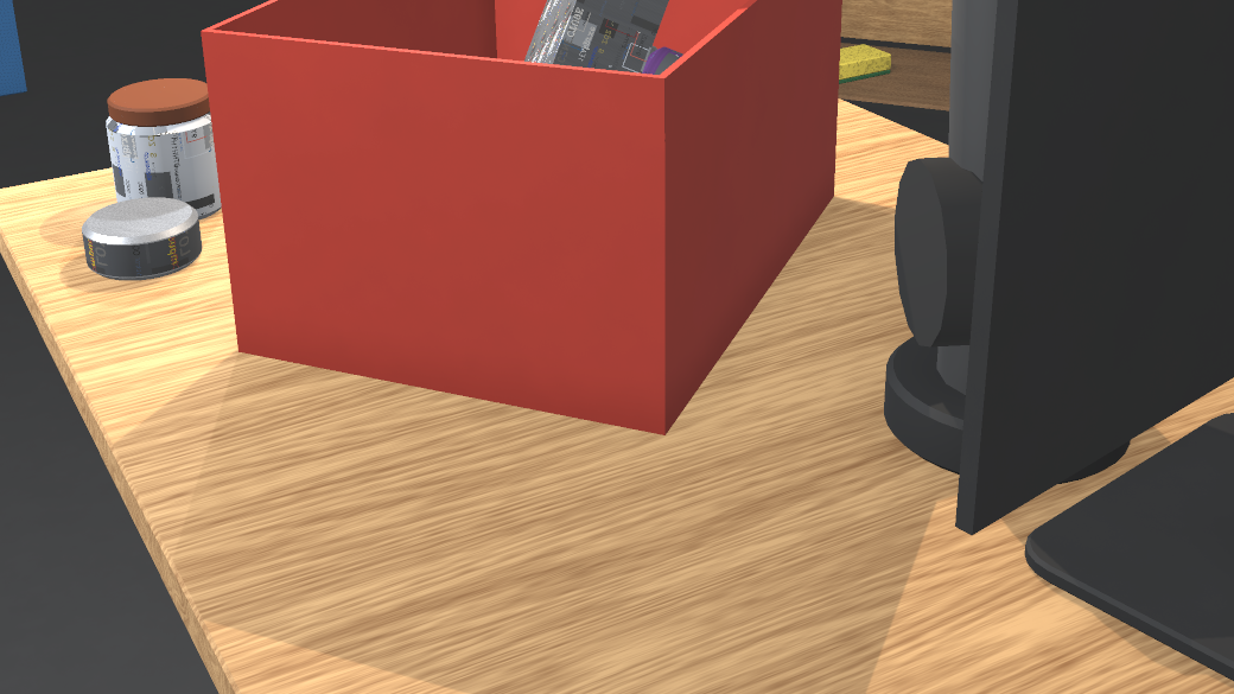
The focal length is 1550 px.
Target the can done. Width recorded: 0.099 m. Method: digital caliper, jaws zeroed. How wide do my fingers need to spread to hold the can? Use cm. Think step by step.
True span = 9.9 cm (from the question)
No estimate is needed, so the answer is 9.9 cm.
